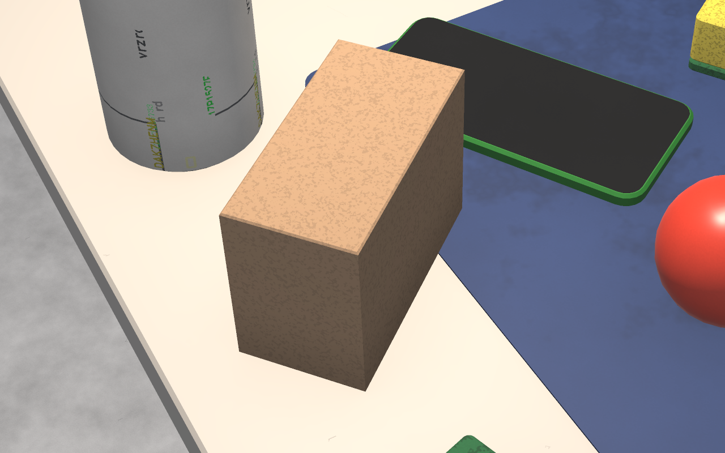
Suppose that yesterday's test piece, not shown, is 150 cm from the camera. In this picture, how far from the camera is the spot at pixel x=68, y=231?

About 187 cm.

